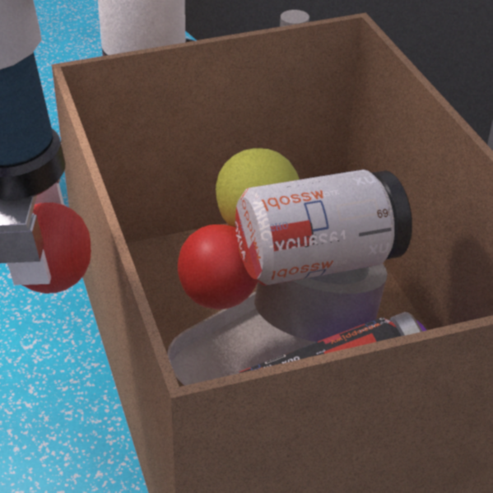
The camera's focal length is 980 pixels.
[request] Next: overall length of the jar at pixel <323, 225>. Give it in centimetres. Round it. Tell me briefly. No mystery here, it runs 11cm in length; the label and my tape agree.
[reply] 11cm.
